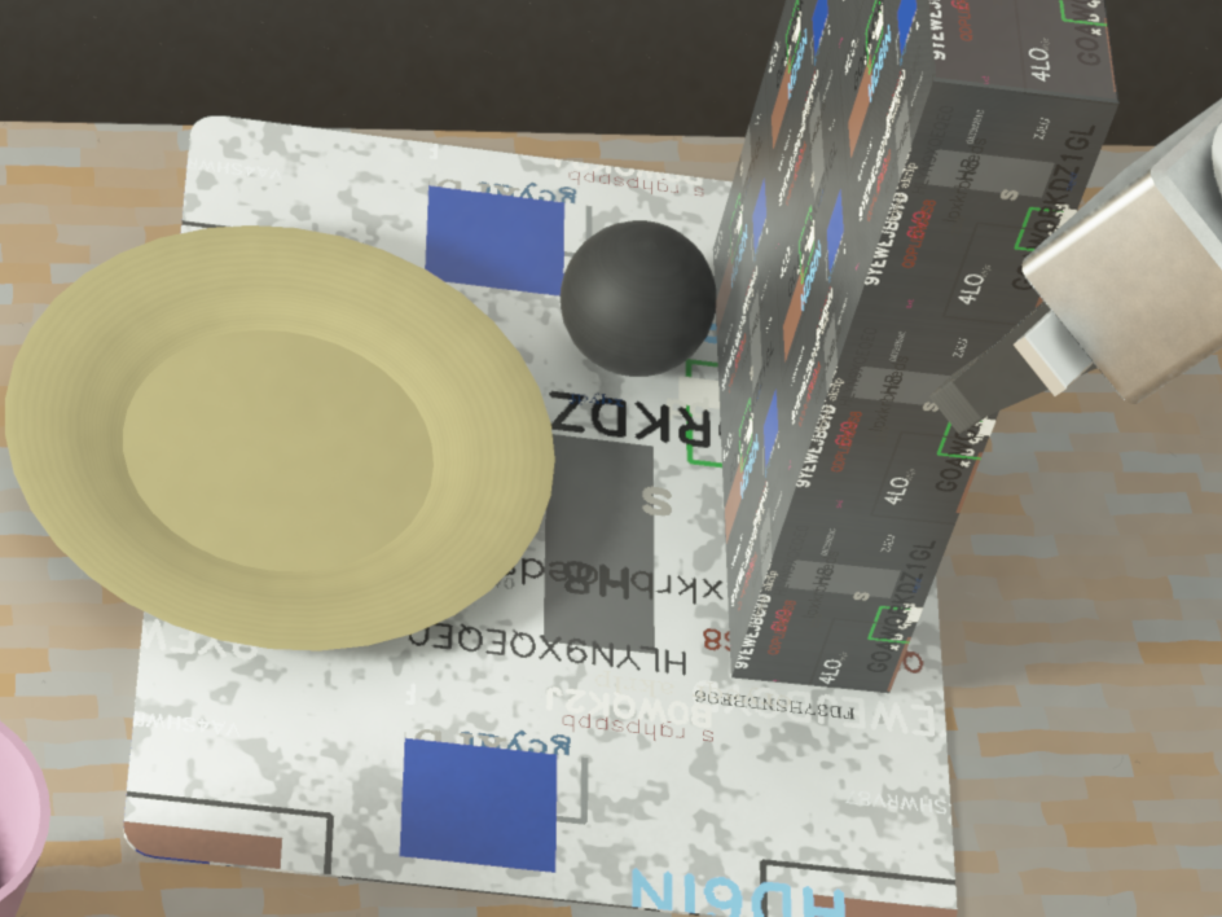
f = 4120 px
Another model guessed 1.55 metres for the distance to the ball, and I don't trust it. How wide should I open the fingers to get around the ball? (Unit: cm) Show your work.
Depth ≈ 147.6 cm
Opposite edges: (559, 298), (716, 298)
Size in the image = 716 - 559 = 157 px
Actual size = depth · size in the image / focal length = 147.6 · 157 / 4120 = 5.6 cm
